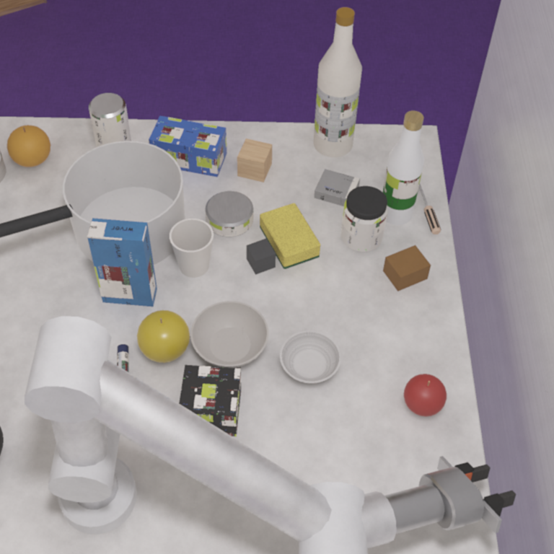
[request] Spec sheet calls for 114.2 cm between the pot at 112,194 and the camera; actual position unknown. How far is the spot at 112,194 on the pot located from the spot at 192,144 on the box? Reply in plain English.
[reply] Going straight from the spot at 112,194 on the pot to the spot at 192,144 on the box covers 17.2 cm.
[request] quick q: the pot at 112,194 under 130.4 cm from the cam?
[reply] No.
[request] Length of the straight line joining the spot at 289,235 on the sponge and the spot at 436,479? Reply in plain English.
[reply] The Euclidean distance from the spot at 289,235 on the sponge to the spot at 436,479 measures 52.8 cm.
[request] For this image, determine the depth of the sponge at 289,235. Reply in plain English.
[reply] Along the camera's viewing axis, the sponge at 289,235 is 149.8 cm out.
